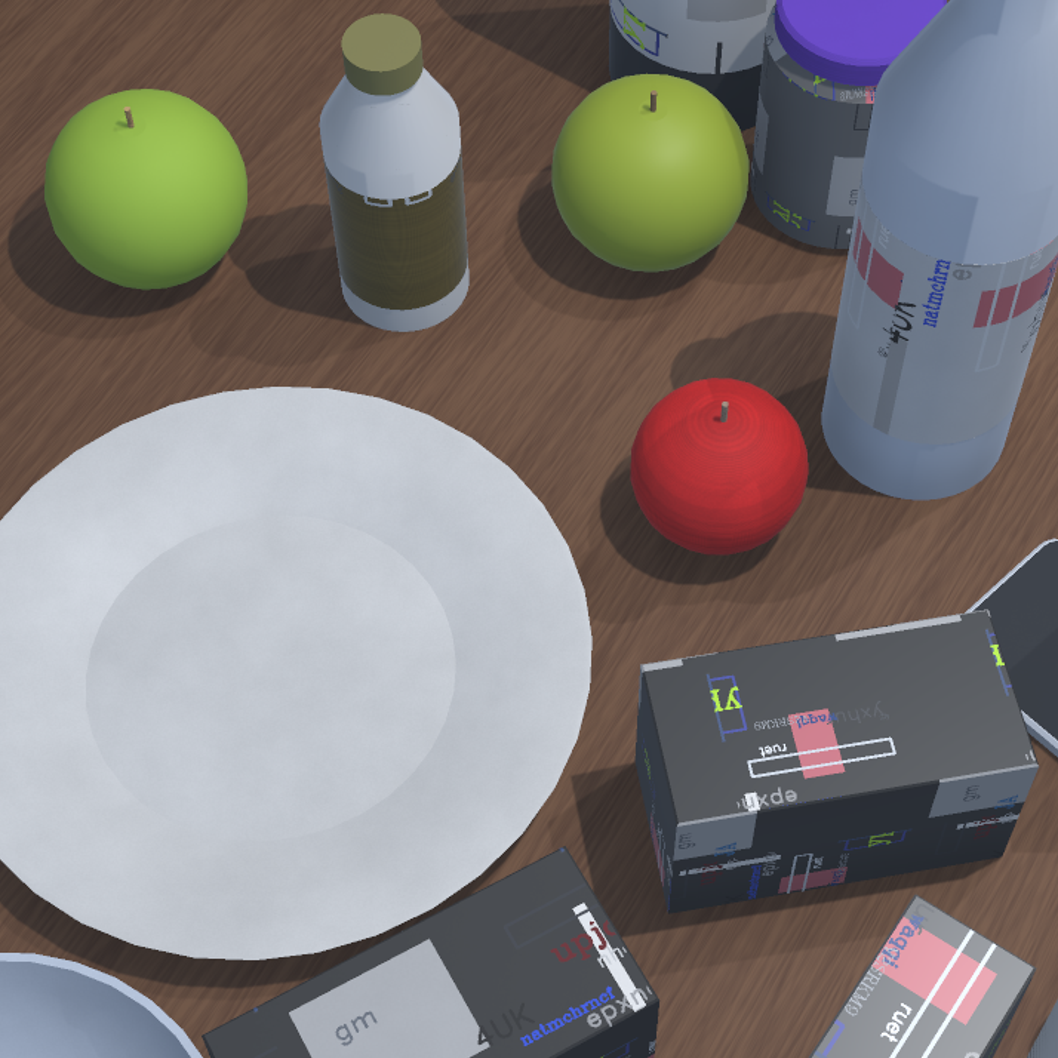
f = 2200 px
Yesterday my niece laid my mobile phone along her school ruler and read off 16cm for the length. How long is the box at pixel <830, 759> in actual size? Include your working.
Distance ≈ 77.1 cm
Edges: (642, 791), (1024, 726)
Span in pixels = √((1024 − 642)² + (791 − 726)²) = 387 px
True span = distance × span in pixels ÷ focal length = 77.1 × 387 ÷ 2200 = 13.6 cm
